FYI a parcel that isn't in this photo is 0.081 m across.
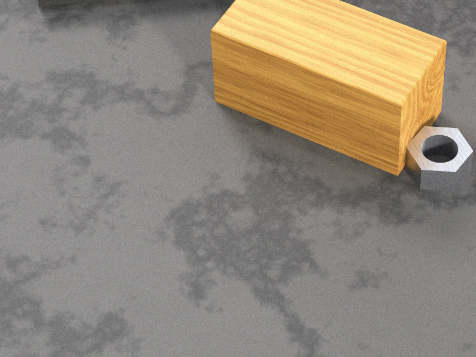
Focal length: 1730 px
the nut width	0.029 m
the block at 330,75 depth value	0.744 m
